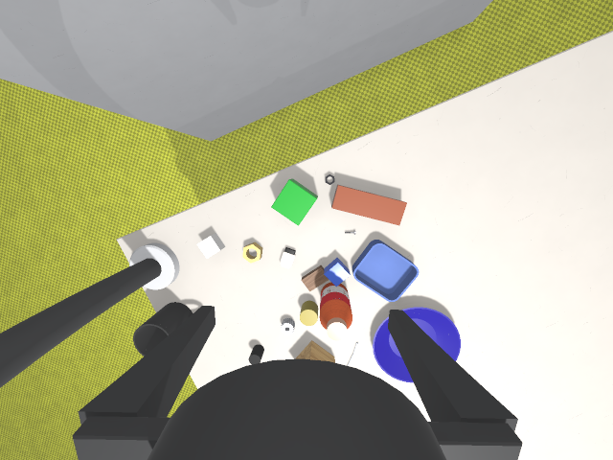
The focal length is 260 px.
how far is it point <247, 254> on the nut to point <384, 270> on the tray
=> Close to 25.6 centimeters.
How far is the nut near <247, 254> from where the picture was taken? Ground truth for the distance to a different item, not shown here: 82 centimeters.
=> Roughly 48.3 centimeters.
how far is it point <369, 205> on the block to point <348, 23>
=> Looks like 55.9 centimeters.
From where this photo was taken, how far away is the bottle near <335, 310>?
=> Depth: 40 centimeters.
